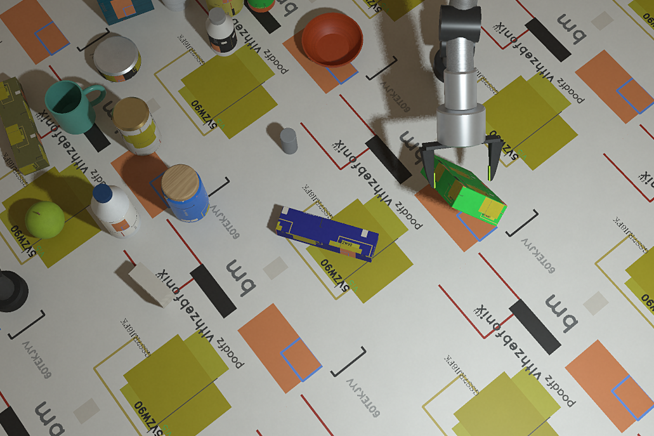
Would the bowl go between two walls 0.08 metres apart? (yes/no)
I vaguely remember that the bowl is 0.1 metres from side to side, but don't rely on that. No.
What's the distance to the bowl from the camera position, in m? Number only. 1.82
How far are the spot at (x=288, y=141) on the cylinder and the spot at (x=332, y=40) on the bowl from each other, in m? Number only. 0.25
